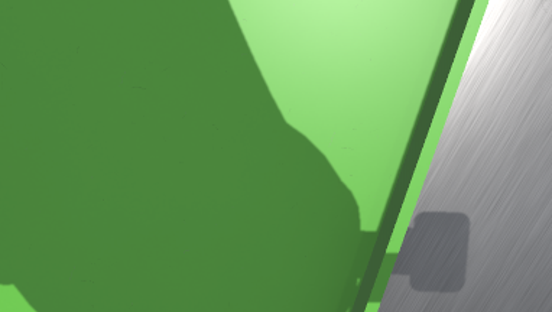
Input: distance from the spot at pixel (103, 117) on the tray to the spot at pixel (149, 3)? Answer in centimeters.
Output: 2.9
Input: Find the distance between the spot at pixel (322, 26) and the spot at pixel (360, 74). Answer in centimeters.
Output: 1.4
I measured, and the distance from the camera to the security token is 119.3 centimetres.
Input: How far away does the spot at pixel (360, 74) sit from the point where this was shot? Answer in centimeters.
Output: 20.9
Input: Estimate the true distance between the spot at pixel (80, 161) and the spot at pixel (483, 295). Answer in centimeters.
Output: 10.5
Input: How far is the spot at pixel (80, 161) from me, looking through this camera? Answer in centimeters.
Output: 21.5
